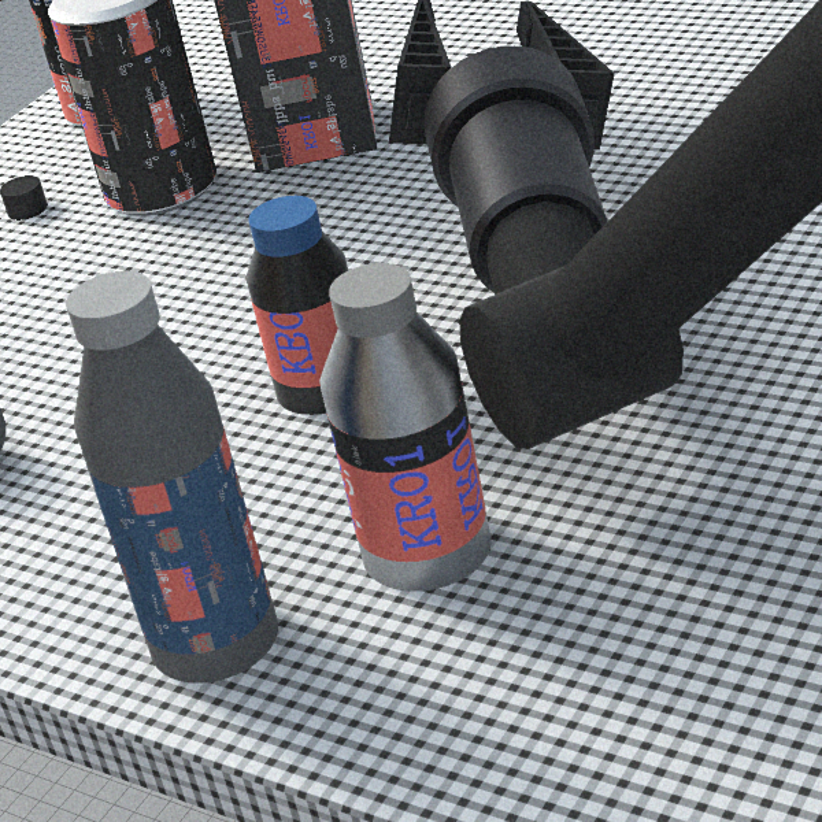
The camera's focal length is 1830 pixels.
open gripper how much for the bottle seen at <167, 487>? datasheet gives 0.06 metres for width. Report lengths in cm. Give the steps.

Real size ≈ 6.0 cm (from the question)
No estimate is needed, so the answer is 6.0 cm.
